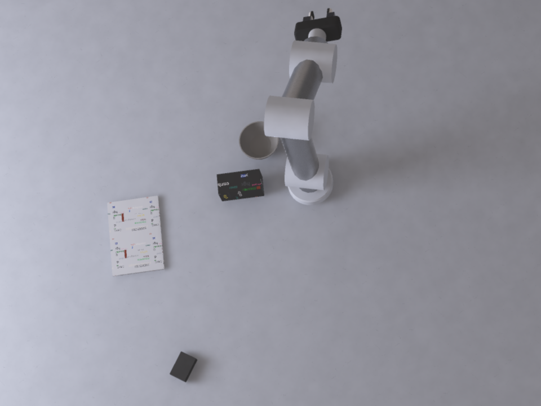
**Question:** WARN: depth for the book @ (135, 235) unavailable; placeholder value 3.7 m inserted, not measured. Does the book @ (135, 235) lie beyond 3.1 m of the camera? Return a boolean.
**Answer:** true

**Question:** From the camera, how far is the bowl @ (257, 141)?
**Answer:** 3.8 m

